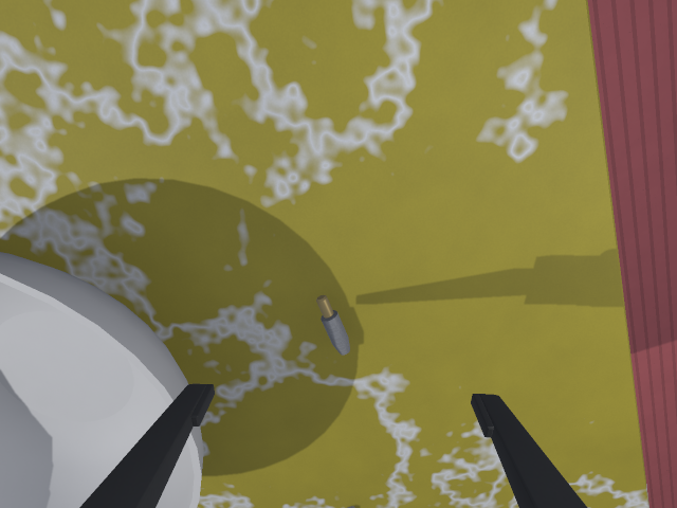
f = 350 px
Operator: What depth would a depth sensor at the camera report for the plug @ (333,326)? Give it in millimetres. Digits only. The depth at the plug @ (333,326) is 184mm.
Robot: 184
